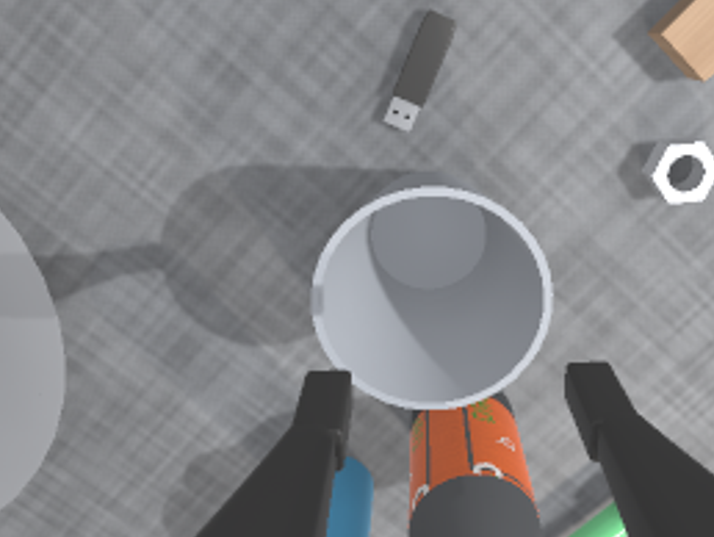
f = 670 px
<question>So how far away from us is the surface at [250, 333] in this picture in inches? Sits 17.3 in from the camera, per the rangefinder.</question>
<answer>17.3 in</answer>
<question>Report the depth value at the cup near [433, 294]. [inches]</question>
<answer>16 in</answer>
